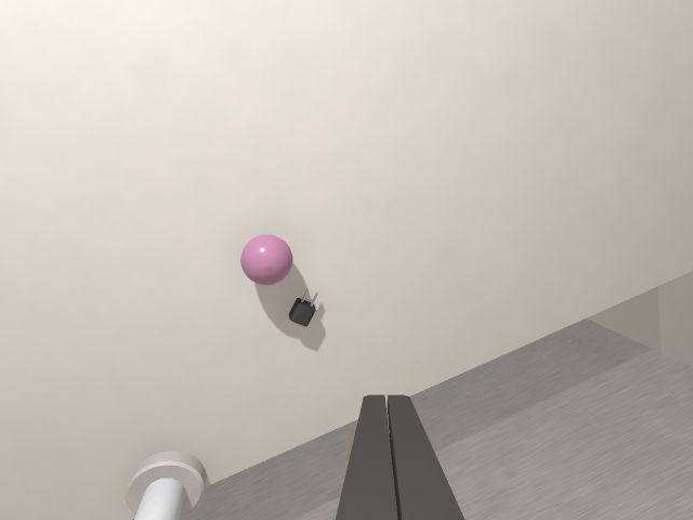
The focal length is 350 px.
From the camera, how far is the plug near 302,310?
Approximately 41.9 centimeters
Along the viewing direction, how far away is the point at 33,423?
Approximately 40.9 centimeters
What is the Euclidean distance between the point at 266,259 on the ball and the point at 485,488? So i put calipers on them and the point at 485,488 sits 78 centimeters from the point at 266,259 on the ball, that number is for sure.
78 centimeters
